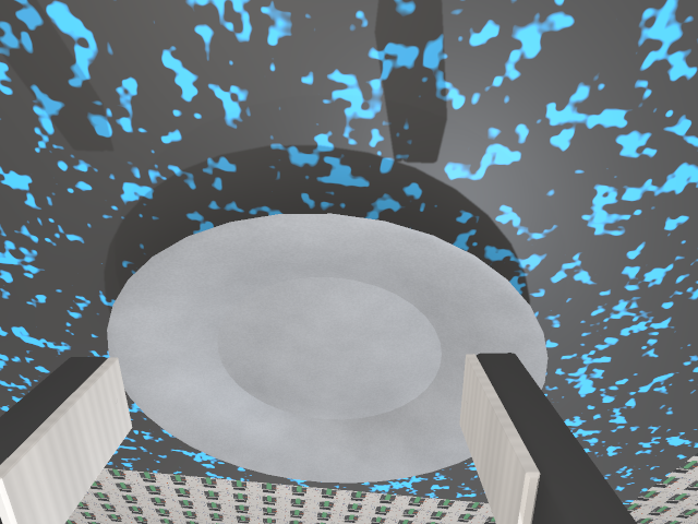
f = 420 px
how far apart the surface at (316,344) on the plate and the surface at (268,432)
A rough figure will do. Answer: 7 centimeters
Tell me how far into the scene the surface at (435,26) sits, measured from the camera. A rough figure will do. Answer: 10 centimeters
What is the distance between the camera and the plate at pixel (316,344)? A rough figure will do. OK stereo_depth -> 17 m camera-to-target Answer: That 17 m doesn't fit this picture. I'd estimate 17 centimeters.
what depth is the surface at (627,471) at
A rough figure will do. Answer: 24 centimeters
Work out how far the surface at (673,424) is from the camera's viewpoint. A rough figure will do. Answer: 21 centimeters
